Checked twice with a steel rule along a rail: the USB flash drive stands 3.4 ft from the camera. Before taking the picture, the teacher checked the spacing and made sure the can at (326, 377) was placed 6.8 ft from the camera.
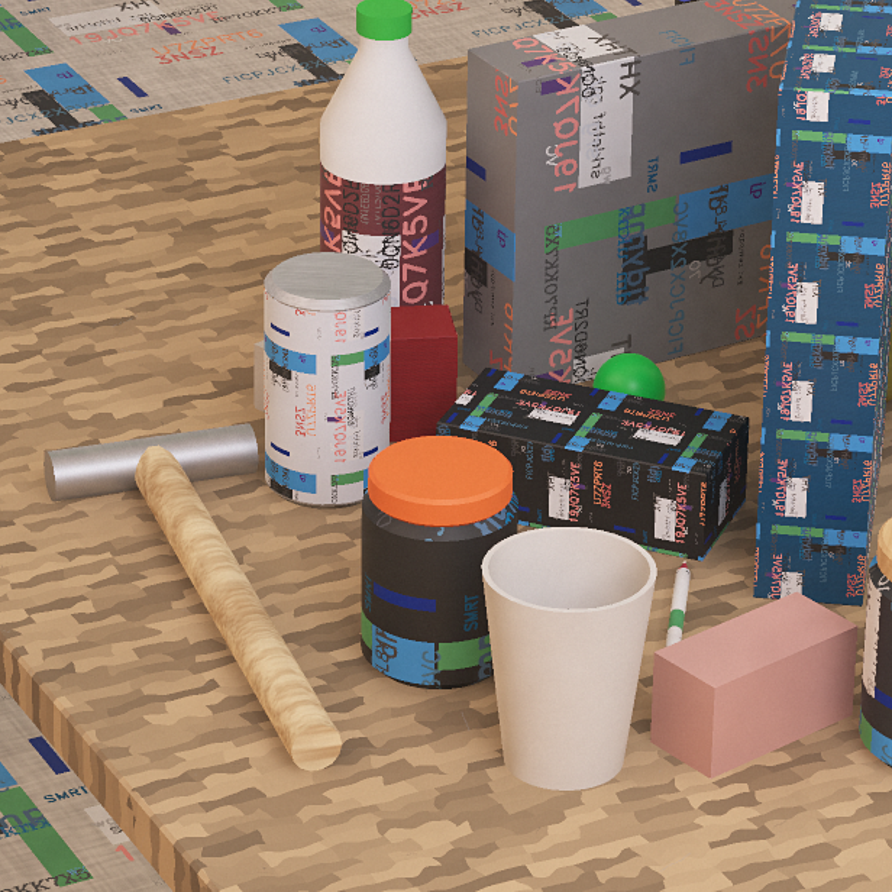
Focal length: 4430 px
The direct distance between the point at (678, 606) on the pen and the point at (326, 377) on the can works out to 0.7 ft.
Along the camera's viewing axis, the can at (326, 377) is 6.8 ft out.
